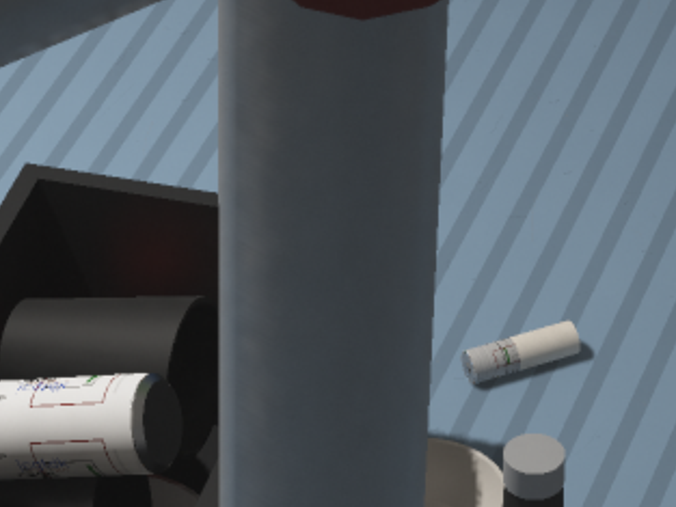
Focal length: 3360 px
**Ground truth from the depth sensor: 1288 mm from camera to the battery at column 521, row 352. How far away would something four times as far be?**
5152 mm

